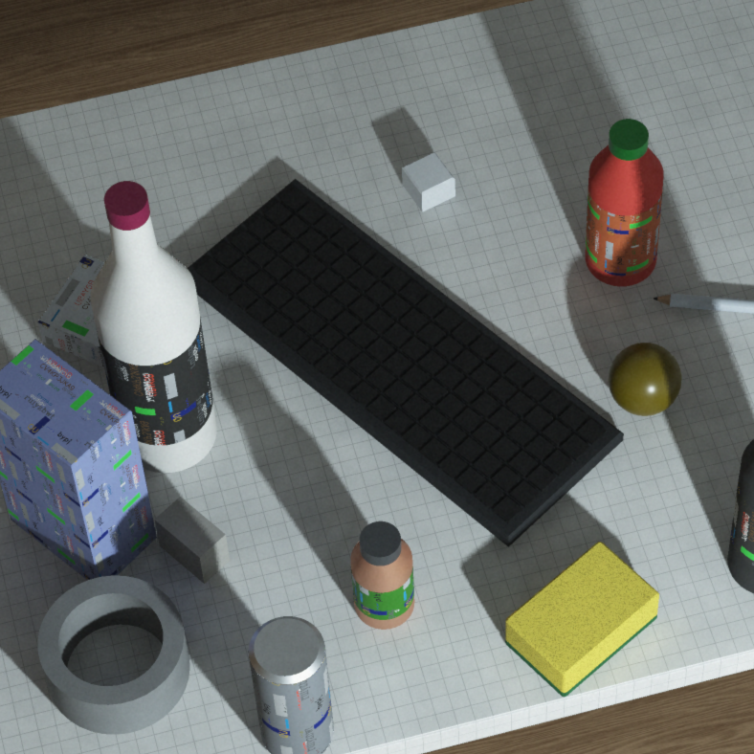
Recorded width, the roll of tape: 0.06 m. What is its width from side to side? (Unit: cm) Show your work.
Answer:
Physical span ≈ 6.0 cm (your figure)
Answer: 6.0 cm
